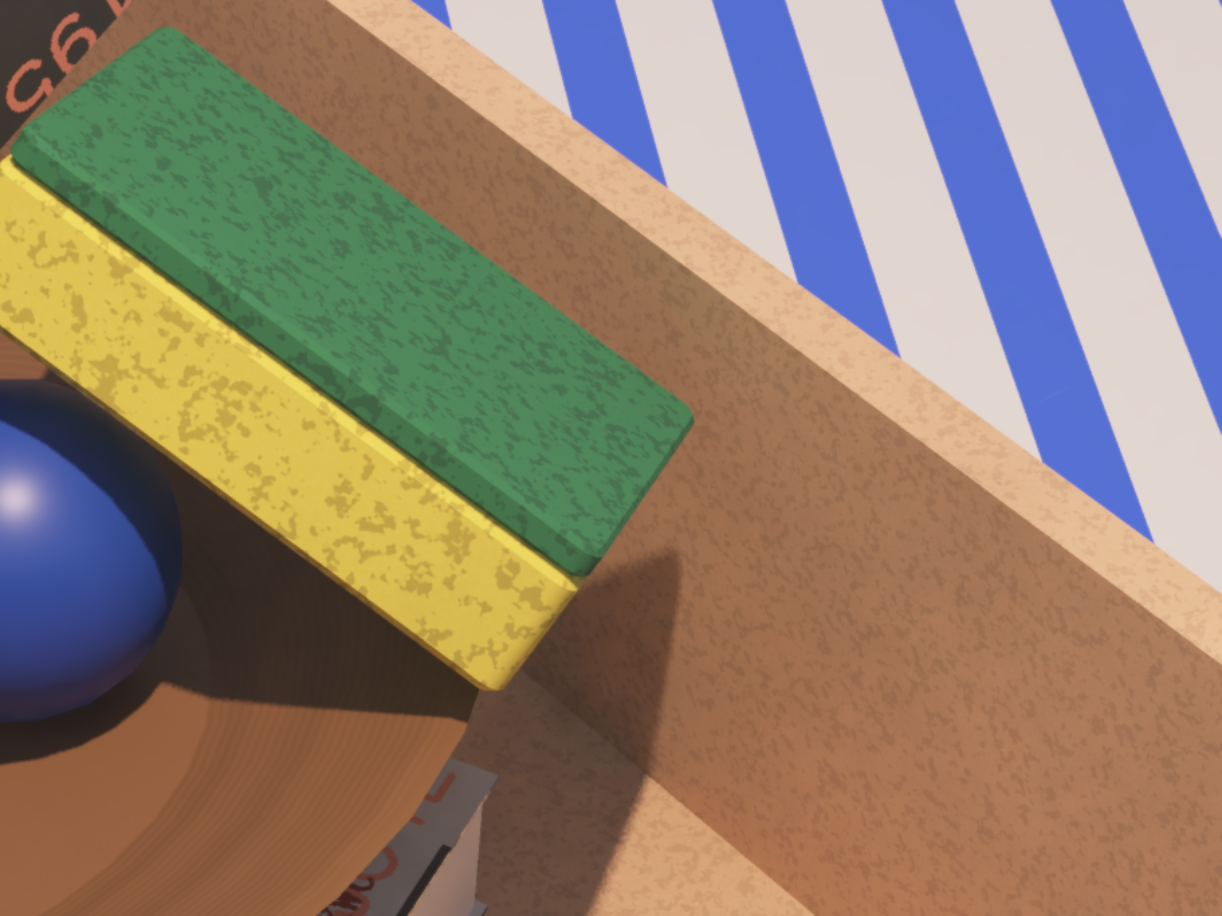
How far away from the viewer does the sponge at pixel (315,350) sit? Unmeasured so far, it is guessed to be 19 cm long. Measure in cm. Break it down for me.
True size ≈ 11.0 cm
Edges: (23, 130), (600, 559)
Size in pixels = √((600 − 23)² + (559 − 130)²) = 719 px
Focal length ≈ 4710 px
Depth = focal length × true size ÷ size in pixels = 4710 × 11.0 ÷ 719 = 72.1 cm
